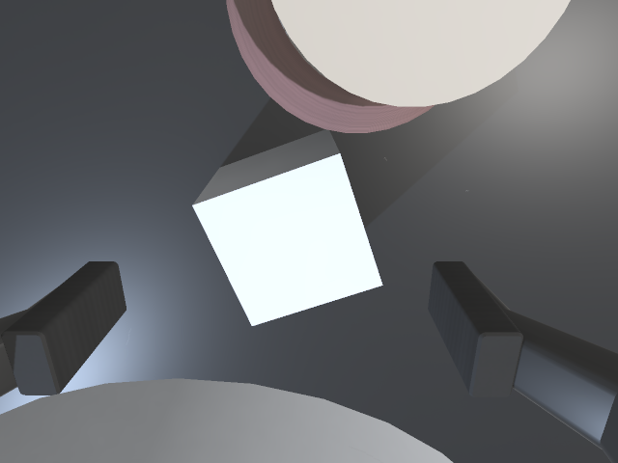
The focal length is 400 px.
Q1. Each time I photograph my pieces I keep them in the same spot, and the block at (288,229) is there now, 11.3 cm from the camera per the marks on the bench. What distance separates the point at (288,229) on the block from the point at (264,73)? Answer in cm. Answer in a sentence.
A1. The Euclidean distance from the point at (288,229) on the block to the point at (264,73) measures 5.7 cm.

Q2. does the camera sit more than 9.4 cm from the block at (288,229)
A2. Yes

